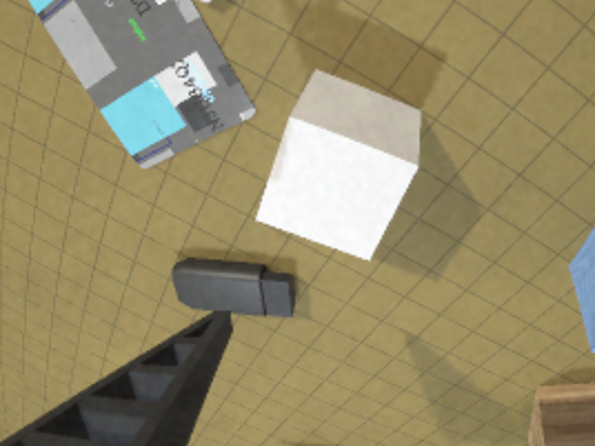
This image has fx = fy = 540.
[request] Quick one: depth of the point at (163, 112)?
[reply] Its depth is about 18.1 cm.
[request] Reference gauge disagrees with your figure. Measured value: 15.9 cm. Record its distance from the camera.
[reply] The depth is 15.9 cm.
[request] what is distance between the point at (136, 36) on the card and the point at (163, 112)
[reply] I get 2.5 cm.
